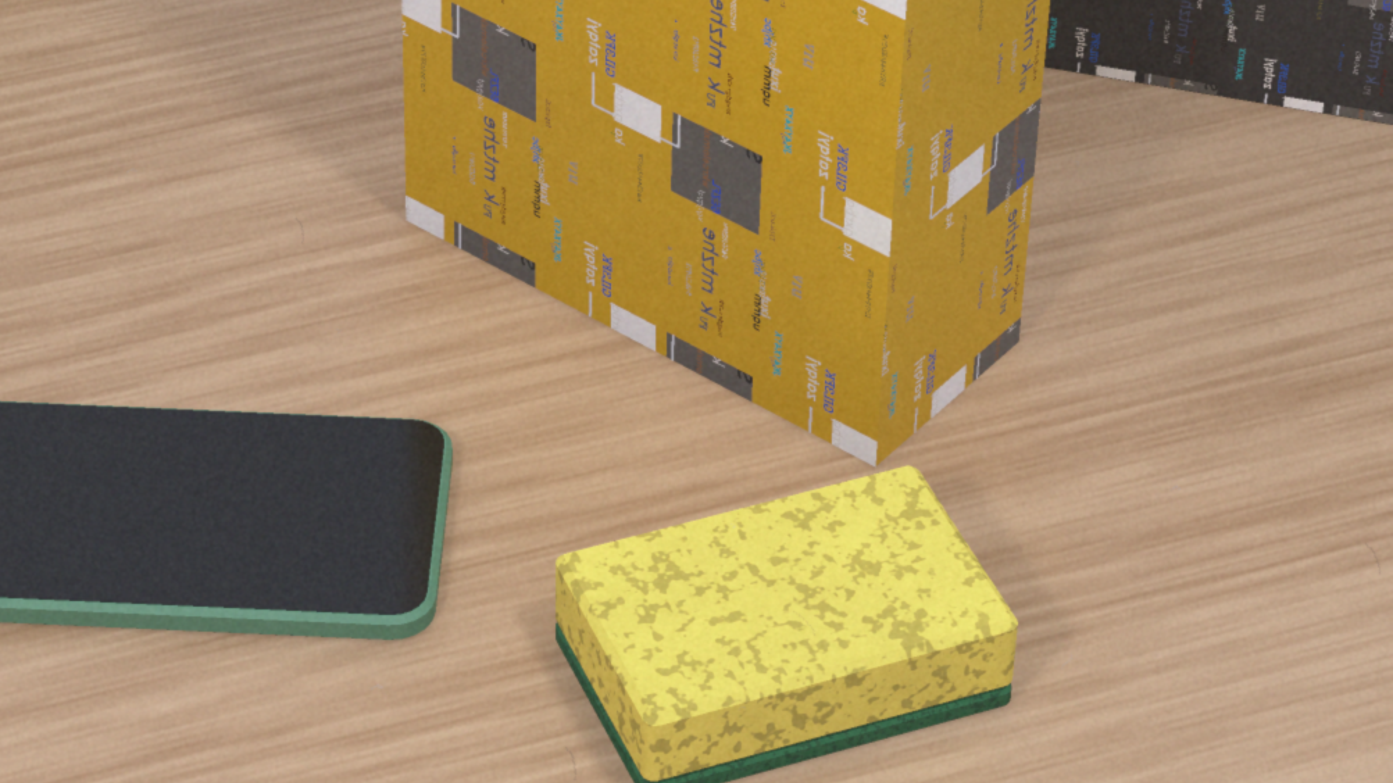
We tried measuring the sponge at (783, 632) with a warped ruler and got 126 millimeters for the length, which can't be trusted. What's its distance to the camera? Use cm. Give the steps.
True span ~ 10.2 cm
Edge pixels: (581, 685), (986, 575)
Apparent span = sqrt((986 - 581)**2 + (685 - 575)**2) = 420 px
Focal length ~ 4780 px
Depth = focal length * true span / apparent span = 4780 * 10.2 / 420 = 116.1 cm
